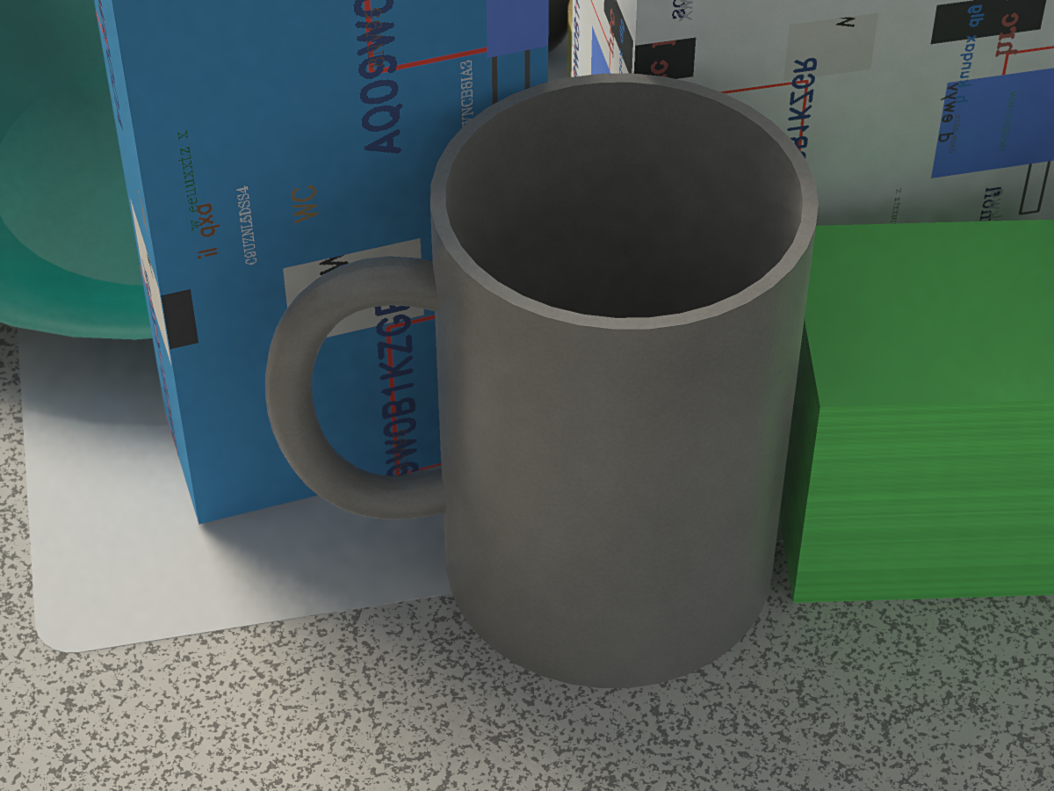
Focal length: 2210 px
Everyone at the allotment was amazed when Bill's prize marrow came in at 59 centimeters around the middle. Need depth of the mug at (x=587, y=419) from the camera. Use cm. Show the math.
Physical size ≈ 10.8 cm
Endpoints: (273, 337), (793, 402)
Apparent size = √((793 − 273)² + (402 − 337)²) = 524 px
Distance = focal length × physical size ÷ apparent size = 2210 × 10.8 ÷ 524 = 45.5 cm
